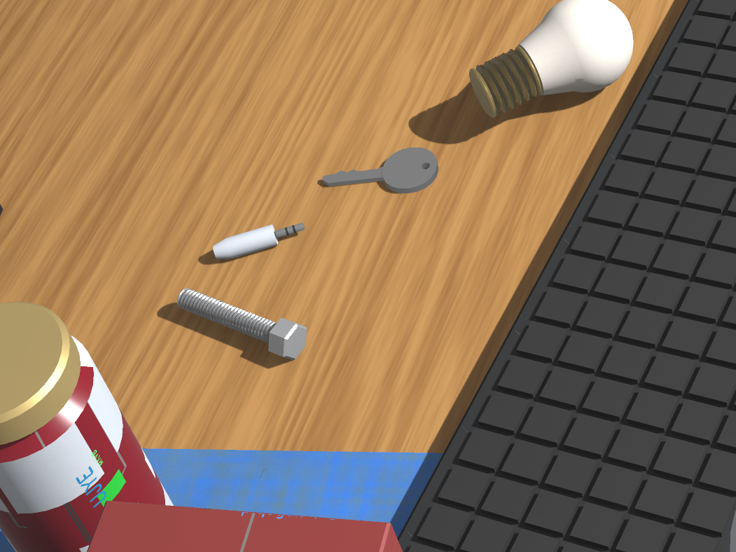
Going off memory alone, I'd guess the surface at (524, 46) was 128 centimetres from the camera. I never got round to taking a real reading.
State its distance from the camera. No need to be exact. 90 centimetres
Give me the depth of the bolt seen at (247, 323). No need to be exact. 86 centimetres
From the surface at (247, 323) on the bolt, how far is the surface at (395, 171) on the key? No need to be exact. 11 centimetres
